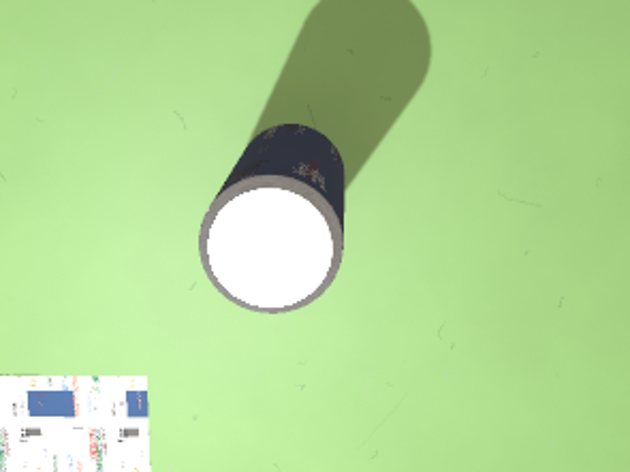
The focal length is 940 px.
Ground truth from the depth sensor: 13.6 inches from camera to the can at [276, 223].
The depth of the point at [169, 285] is 19.5 inches.
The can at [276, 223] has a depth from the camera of 13.6 inches.
